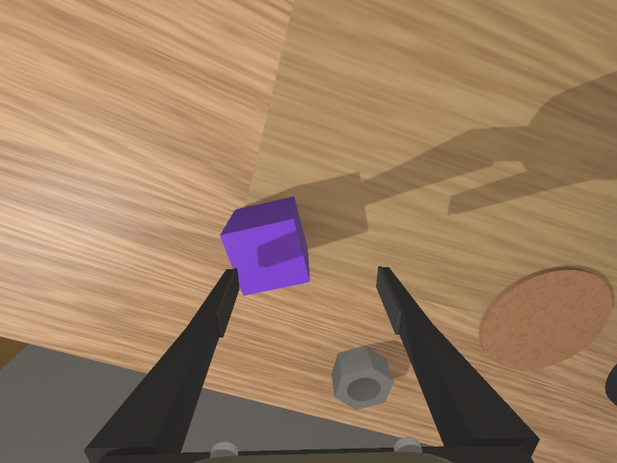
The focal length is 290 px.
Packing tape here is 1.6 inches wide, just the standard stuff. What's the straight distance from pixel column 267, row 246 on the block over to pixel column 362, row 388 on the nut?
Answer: ~6 inches
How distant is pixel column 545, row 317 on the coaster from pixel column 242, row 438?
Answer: ~17.4 inches
